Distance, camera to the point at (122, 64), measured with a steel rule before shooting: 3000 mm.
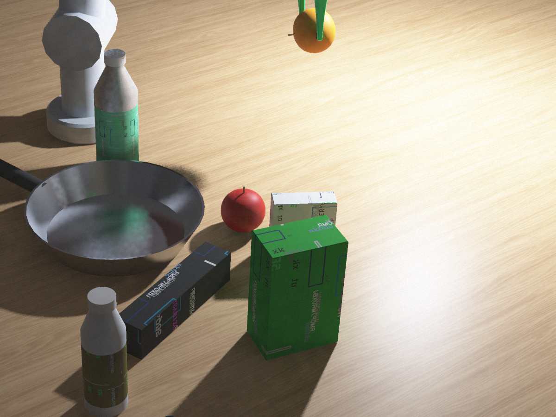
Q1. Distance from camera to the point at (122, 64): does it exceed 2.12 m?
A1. Yes

